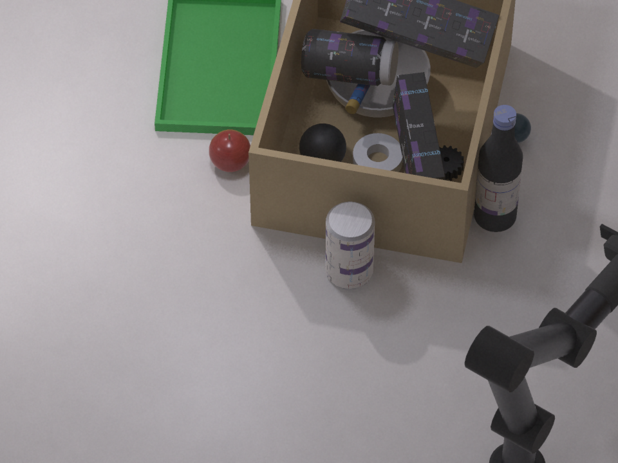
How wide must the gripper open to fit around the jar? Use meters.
The jar: about 0.07m.
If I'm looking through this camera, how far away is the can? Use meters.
3.51m or so.
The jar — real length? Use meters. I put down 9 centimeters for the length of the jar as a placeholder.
0.14m, roughly.
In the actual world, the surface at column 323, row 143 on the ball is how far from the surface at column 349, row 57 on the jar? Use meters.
Around 0.13m, point to point.
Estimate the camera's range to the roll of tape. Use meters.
I'd estimate 3.73m.
